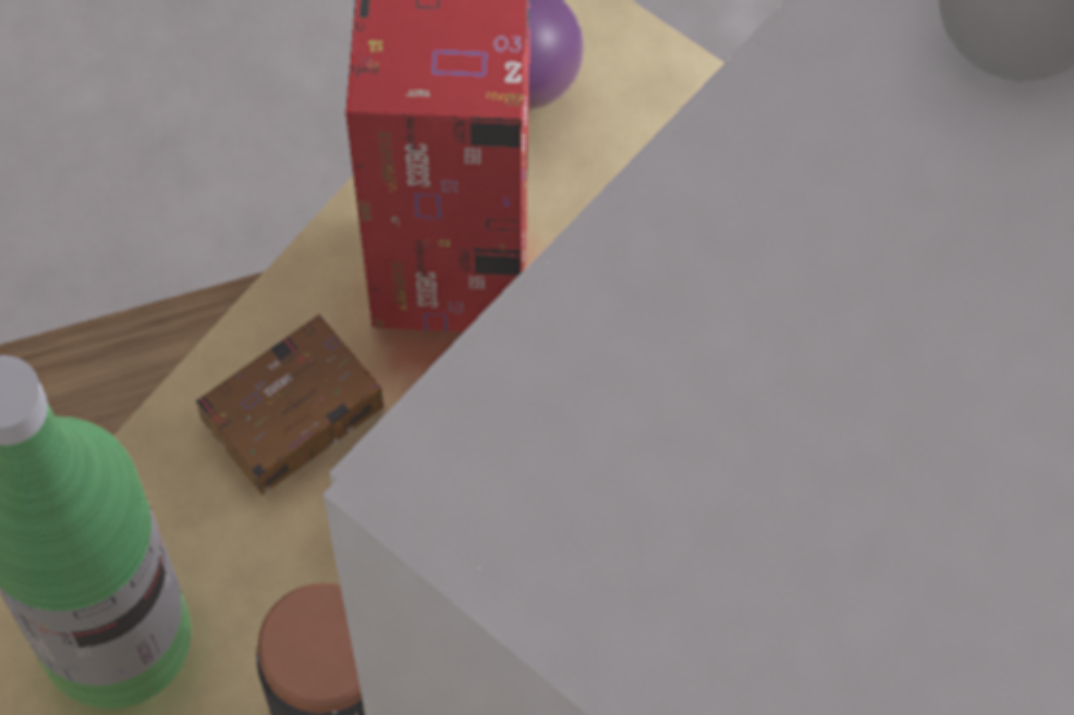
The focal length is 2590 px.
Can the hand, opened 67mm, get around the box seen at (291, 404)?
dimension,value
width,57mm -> Yes.
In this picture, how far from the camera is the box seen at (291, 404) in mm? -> 1288
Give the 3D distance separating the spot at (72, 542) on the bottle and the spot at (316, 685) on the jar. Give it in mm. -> 127
